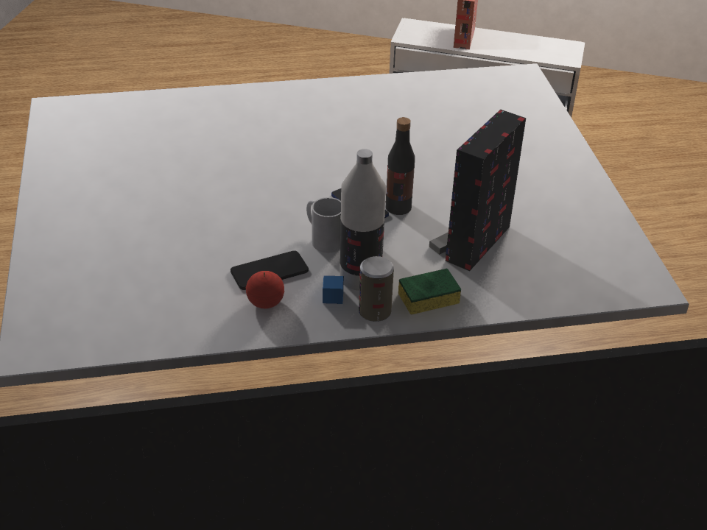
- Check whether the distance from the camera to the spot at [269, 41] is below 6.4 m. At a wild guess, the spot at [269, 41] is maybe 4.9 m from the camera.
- yes
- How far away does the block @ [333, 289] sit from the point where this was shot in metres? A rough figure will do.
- 2 m
